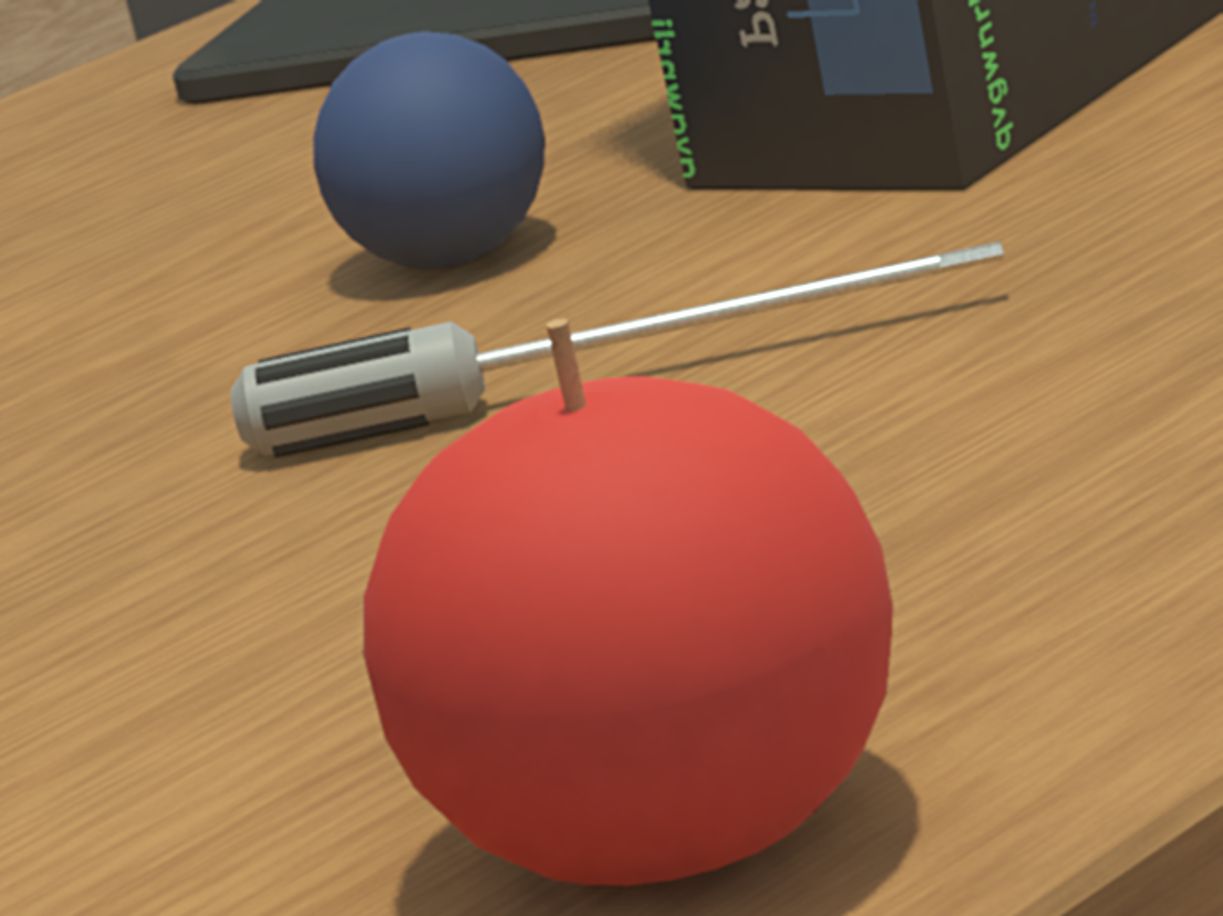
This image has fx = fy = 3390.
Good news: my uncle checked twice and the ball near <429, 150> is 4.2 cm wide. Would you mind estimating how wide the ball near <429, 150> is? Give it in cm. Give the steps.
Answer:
Physical size = 4.2 cm (as stated)
So the width is 4.2 cm.
